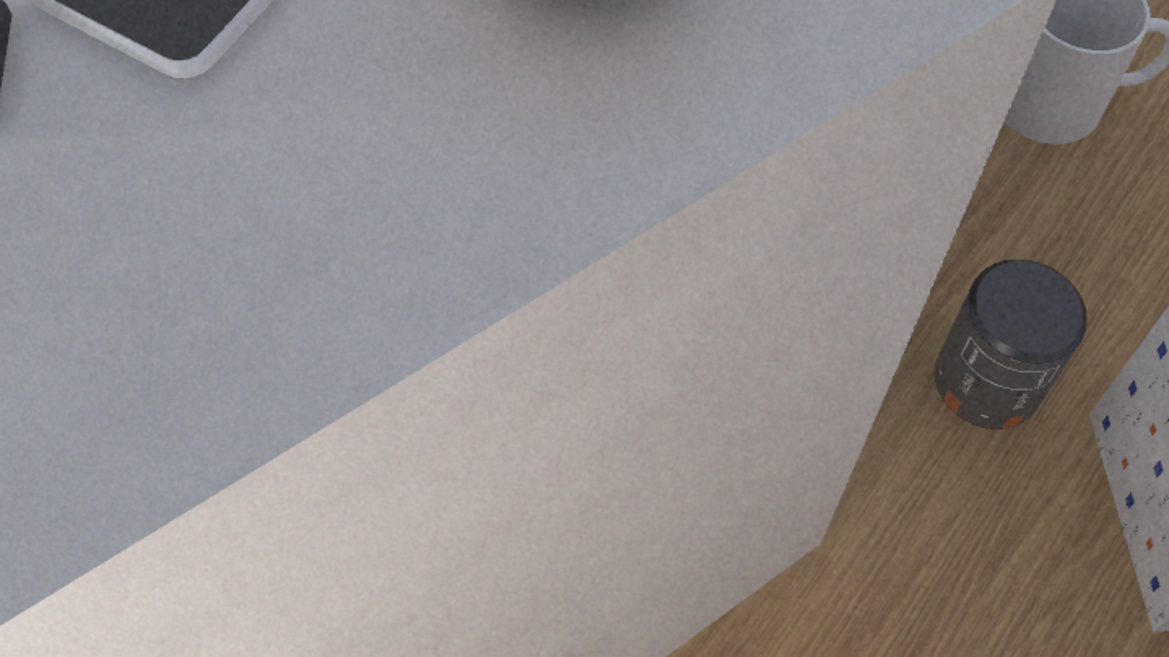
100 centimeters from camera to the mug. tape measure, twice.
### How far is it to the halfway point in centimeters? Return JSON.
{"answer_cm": 50}

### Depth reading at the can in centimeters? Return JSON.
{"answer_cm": 85.8}

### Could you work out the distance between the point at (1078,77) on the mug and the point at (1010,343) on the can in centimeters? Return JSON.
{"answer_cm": 24}

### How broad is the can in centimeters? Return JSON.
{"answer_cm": 6.8}

